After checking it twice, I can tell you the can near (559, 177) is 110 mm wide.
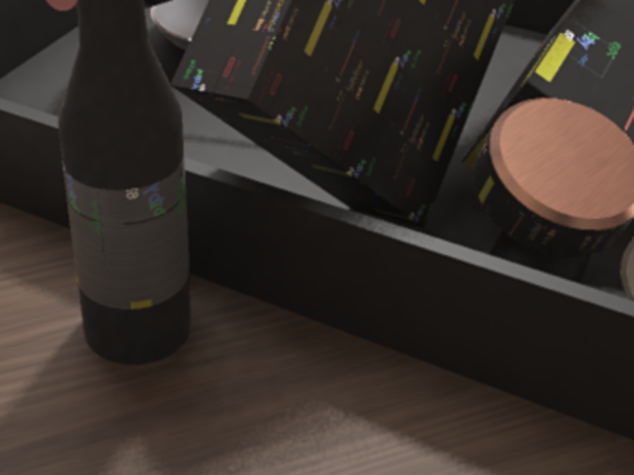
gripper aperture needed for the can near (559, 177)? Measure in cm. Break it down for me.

Real size: about 11.0 cm (your figure)
No estimate is needed, so the answer is 11.0 cm.
